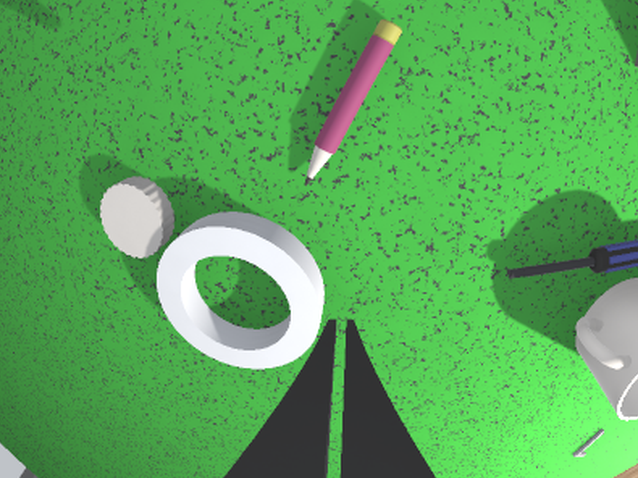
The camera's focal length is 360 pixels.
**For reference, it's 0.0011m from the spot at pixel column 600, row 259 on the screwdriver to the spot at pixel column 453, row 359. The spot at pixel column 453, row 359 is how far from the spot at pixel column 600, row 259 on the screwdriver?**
That 0.0011m doesn't fit this picture. I'd estimate 0.134m.

